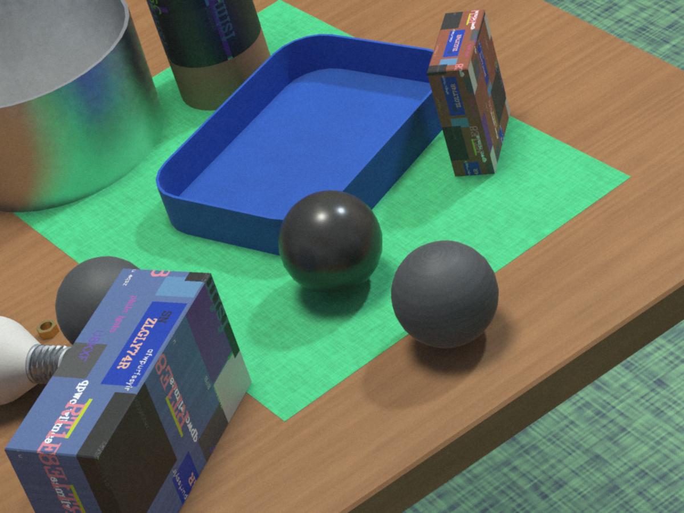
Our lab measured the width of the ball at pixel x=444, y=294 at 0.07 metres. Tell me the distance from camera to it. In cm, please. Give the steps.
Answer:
Actual size = 7.0 cm (from the question)
Edges: (393, 307), (496, 281)
Apparent size = sqrt((496 - 393)**2 + (307 - 281)**2) = 106 px
Focal length ~ 2040 px
Depth = focal length * actual size / apparent size = 2040 * 7.0 / 106 = 134.7 cm
